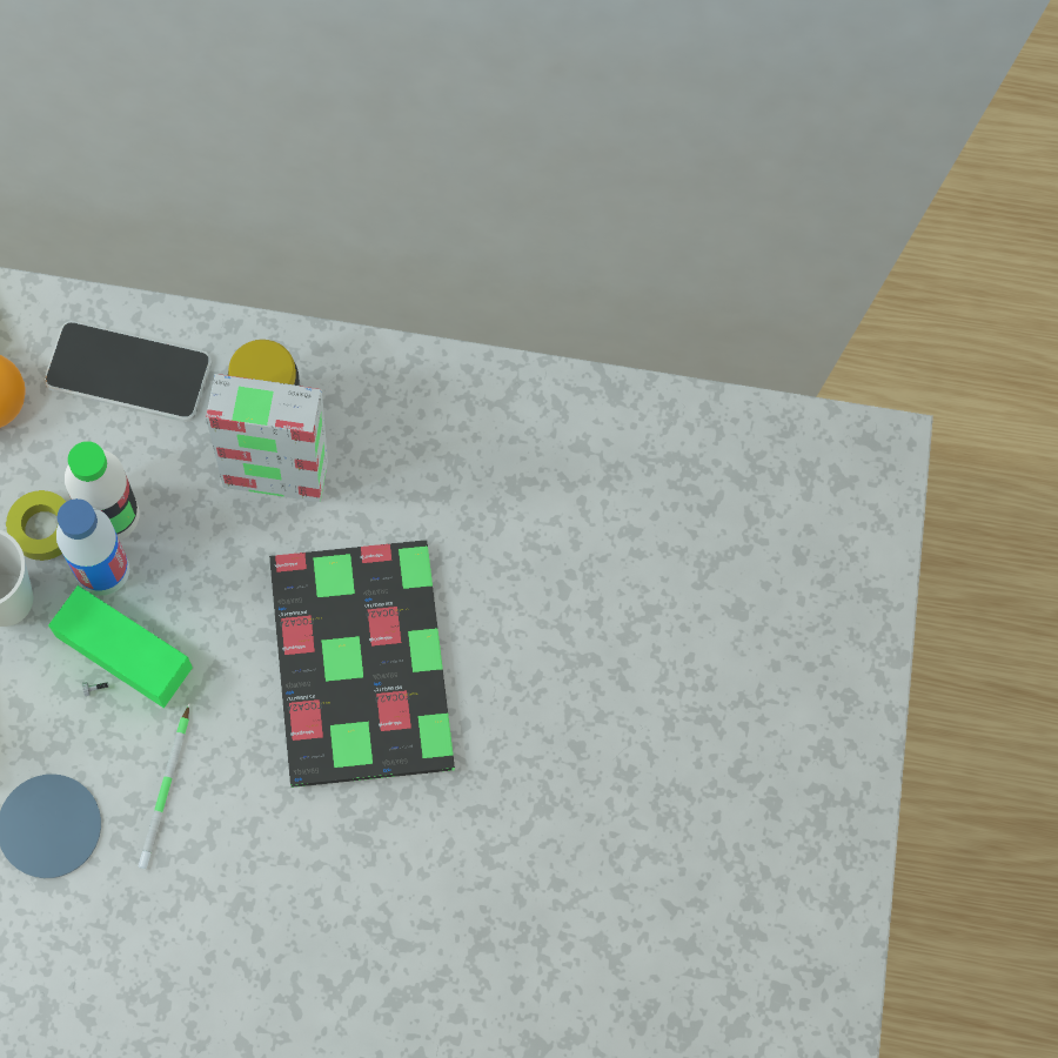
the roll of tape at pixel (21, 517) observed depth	5.1 feet
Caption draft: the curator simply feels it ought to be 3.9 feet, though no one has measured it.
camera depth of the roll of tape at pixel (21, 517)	5.1 feet
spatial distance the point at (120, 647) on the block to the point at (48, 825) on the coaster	0.5 feet
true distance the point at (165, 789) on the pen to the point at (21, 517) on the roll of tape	0.9 feet
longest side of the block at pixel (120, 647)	0.4 feet
